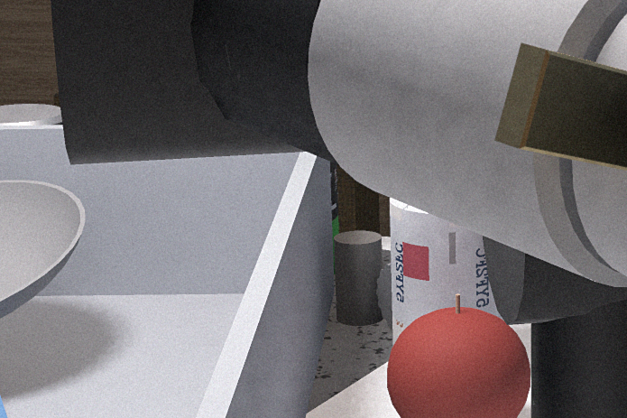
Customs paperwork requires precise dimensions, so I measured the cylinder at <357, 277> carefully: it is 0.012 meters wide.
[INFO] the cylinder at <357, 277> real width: 0.012 meters
